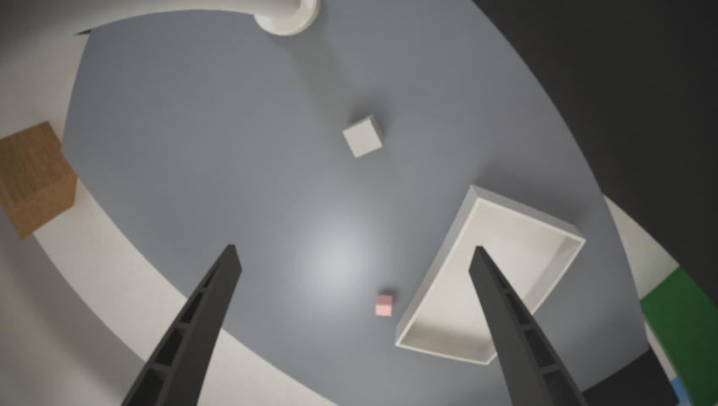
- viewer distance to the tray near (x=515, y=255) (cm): 43
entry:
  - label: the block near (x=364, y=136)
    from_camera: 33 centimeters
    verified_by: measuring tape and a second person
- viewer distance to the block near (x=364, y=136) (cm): 33
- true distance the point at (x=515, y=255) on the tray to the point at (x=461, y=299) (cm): 11
